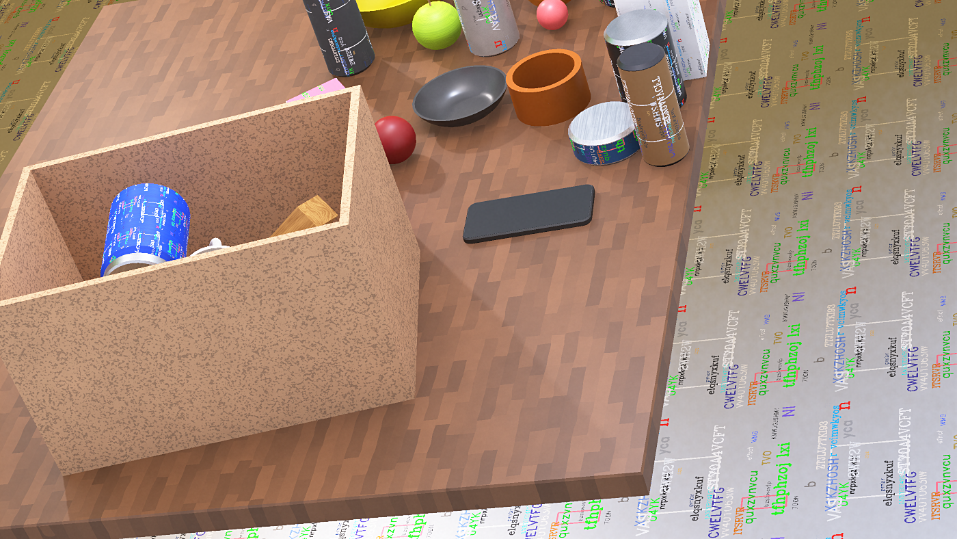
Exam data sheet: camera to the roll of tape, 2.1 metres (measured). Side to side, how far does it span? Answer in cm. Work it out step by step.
Depth ~ 210.0 cm, as given
Opposite edges: (511, 99), (585, 76)
Size in pixels = sqrt((585 - 511)**2 + (99 - 76)**2) = 77 px
Focal length ~ 2090 px
Real size = depth * size in pixels / focal length = 210.0 * 77 / 2090 = 7.7 cm
